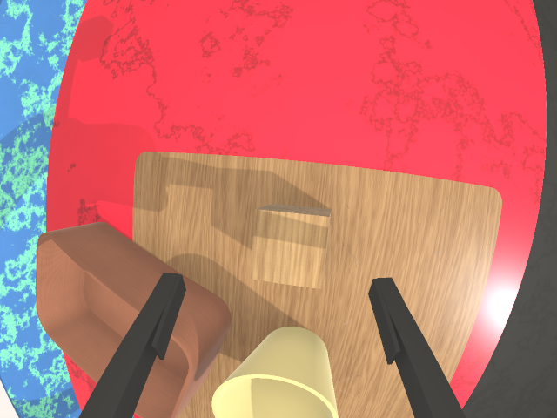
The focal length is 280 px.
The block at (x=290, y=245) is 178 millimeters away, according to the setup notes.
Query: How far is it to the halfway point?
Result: That would be 89 millimeters.
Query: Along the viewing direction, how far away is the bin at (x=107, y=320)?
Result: The range from the camera to the bin at (x=107, y=320) is 283 millimeters.
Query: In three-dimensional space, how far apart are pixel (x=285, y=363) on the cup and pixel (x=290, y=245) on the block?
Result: As the crow flies, pixel (x=285, y=363) on the cup to pixel (x=290, y=245) on the block is 79 millimeters.
